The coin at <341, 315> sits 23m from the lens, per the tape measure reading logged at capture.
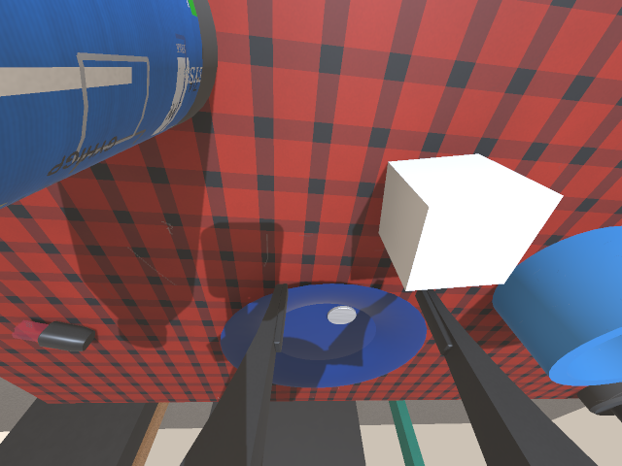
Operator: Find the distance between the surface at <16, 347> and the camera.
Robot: 0.183m
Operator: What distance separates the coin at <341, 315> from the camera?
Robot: 23m can't be right. It looks like about 0.16m.
